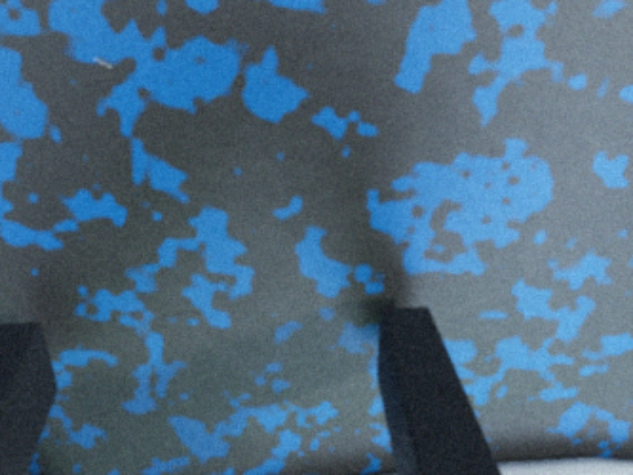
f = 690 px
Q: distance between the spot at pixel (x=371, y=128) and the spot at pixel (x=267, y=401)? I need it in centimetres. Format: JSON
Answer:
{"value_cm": 5}
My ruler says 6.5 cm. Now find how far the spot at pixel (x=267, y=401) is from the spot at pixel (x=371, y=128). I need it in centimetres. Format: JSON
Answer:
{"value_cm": 6.5}
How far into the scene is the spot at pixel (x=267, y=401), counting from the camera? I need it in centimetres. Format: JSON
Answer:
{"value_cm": 14.7}
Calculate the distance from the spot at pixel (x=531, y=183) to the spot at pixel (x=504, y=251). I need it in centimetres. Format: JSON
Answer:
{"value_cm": 1.4}
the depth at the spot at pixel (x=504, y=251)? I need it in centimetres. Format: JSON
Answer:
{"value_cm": 12.9}
